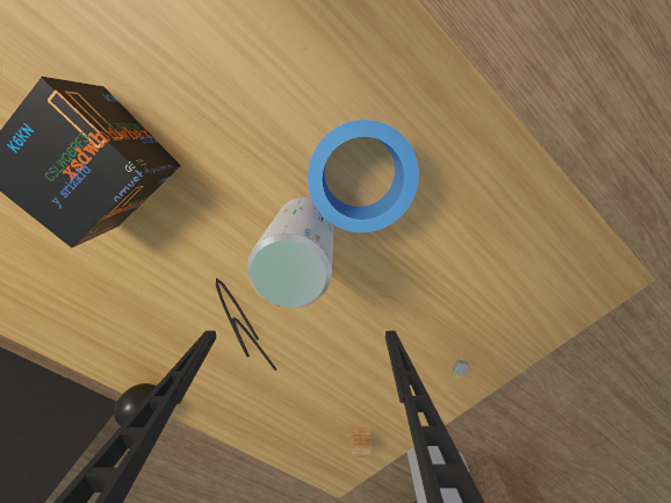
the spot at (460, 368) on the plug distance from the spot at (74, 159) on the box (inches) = 19.6
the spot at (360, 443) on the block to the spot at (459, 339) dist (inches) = 8.9
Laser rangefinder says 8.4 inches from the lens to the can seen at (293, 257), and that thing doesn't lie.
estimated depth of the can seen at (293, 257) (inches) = 8.4
